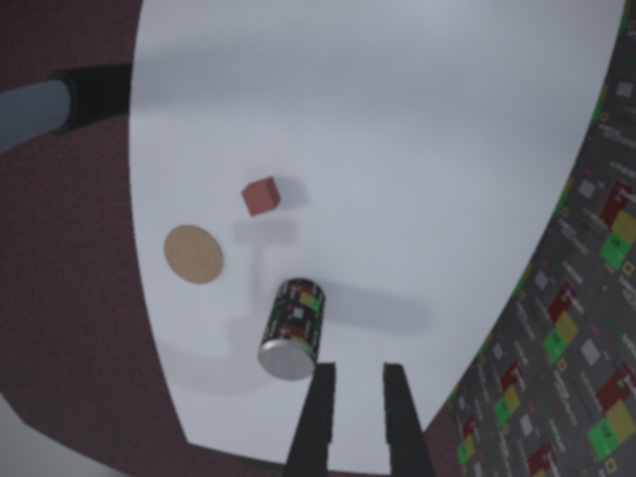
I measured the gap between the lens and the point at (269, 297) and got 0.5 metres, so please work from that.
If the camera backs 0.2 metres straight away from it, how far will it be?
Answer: 0.7 metres
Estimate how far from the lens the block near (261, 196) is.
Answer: 0.389 metres
